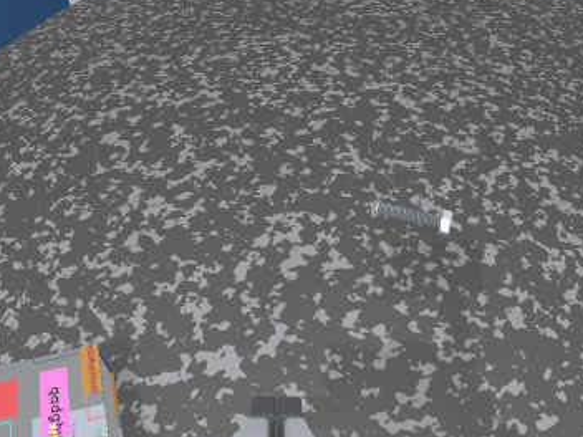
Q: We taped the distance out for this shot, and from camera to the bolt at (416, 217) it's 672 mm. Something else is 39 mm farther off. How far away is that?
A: 711 mm
